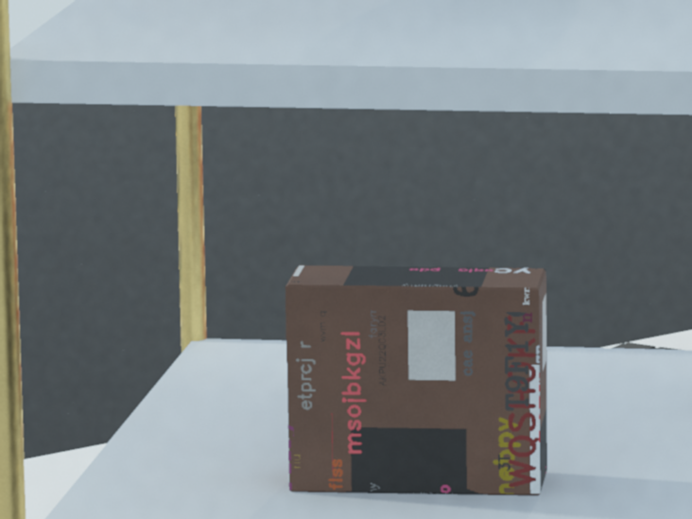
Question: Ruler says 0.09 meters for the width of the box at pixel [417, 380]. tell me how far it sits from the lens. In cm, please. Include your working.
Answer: True size = 9.0 cm (from the question)
Endpoints: (287, 378), (545, 382)
Size in the image = √((545 − 287)² + (382 − 378)²) = 258 px
Focal length ≈ 4500 px
Depth = focal length × true size ÷ size in the image = 4500 × 9.0 ÷ 258 = 157.0 cm
